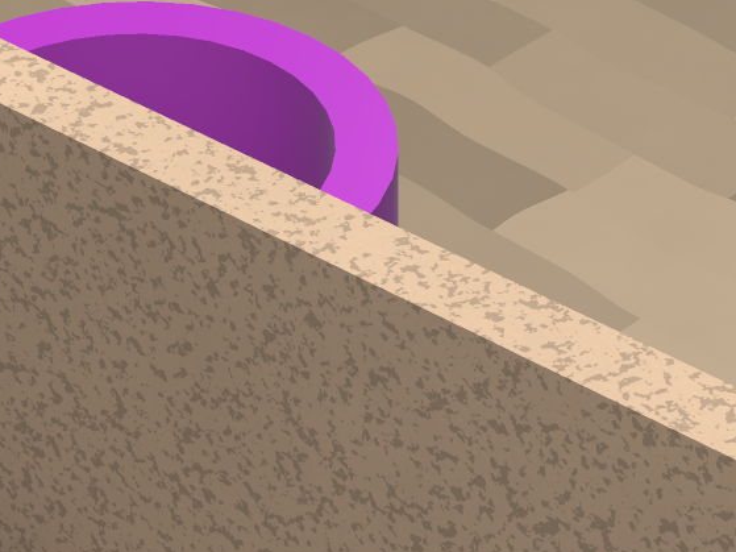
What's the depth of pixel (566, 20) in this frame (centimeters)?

Approx. 206.7 cm

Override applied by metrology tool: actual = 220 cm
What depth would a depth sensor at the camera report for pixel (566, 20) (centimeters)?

220 cm

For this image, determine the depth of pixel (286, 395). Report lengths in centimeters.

Approx. 73.4 cm

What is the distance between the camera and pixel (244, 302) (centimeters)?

Approx. 73 cm

